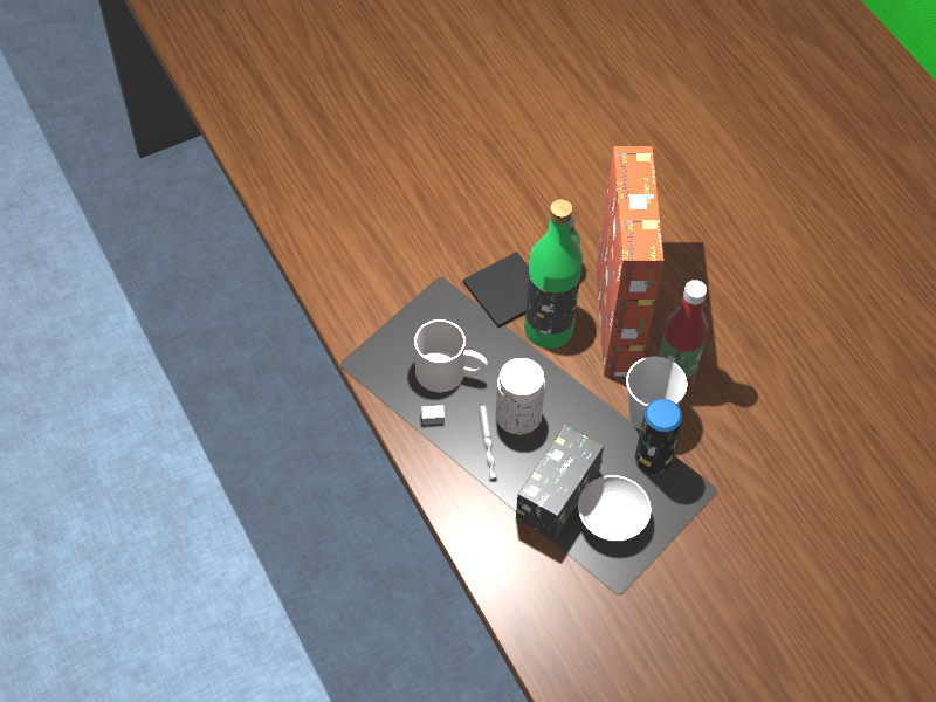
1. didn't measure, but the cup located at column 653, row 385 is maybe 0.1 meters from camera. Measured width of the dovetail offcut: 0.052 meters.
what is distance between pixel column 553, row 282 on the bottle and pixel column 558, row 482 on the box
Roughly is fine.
0.3 meters
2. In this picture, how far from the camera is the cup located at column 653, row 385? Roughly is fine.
2.3 meters
